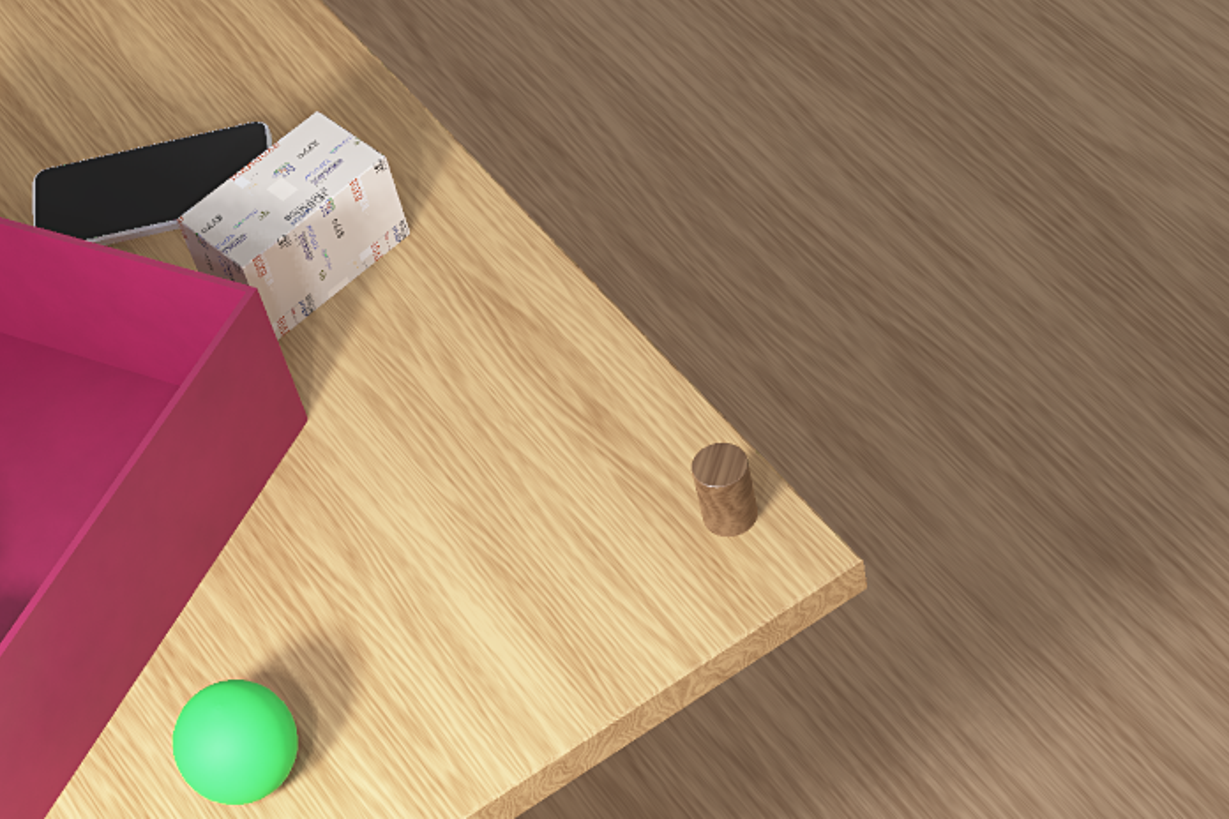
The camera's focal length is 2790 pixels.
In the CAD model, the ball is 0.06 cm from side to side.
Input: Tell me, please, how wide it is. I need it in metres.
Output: It looks closer to 0.06 meters, so I'd double-check that 0.06 cm.
